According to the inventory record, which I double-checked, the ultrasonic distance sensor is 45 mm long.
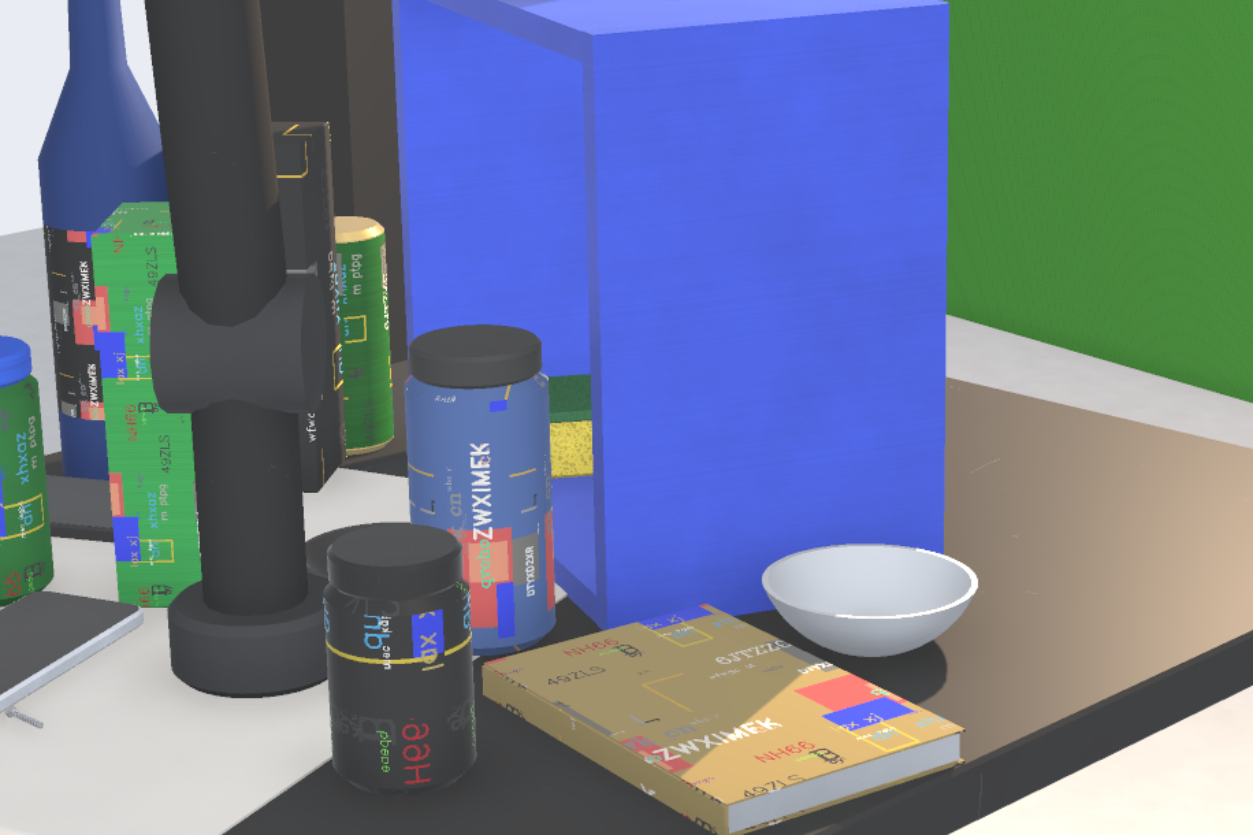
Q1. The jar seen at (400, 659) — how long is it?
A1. Around 111 mm long.

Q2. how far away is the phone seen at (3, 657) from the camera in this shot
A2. The phone seen at (3, 657) sits about 1241 mm away.

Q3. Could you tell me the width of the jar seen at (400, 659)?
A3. 59 mm wide.

